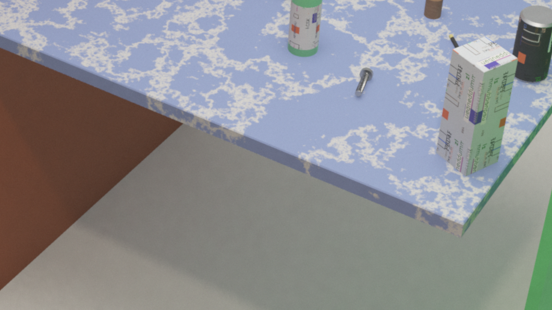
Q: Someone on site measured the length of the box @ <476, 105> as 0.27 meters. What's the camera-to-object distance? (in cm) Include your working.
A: Real size = 27.0 cm (as stated)
Opposite edges: (461, 174), (488, 38)
Size in the image = √((488 − 461)² + (174 − 38)²) = 139 px
Focal length ≈ 1380 px
Depth = focal length × real size / size in the image = 1380 × 27.0 / 139 = 268.1 cm
